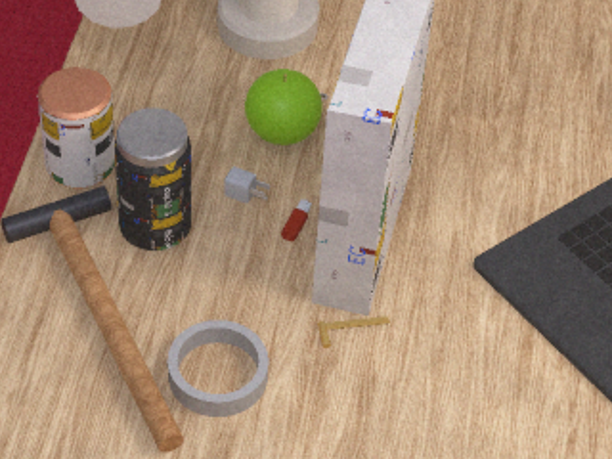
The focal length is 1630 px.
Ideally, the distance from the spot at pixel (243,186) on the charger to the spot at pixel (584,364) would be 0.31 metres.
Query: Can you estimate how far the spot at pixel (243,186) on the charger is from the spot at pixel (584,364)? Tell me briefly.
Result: About 0.38 metres apart.
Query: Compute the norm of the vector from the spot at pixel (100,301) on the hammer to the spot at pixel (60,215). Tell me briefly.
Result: Around 0.12 metres, point to point.
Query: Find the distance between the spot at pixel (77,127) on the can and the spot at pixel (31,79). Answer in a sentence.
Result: It's about 1.12 metres.
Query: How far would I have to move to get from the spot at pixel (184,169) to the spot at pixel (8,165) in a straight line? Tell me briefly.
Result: About 1.07 metres.
